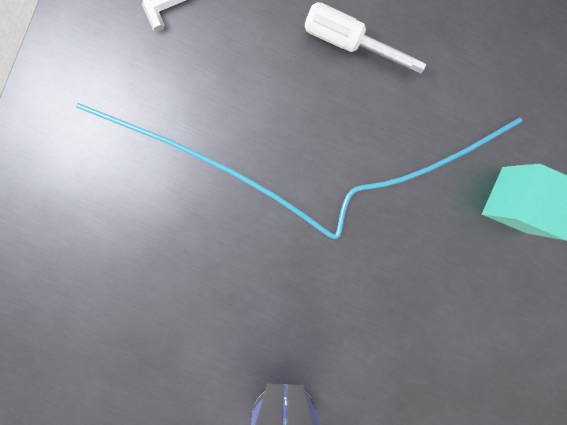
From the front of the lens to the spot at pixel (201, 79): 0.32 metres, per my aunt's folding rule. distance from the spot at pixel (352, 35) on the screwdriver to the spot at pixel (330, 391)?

0.315 metres

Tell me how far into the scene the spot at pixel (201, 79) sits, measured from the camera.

0.32 metres

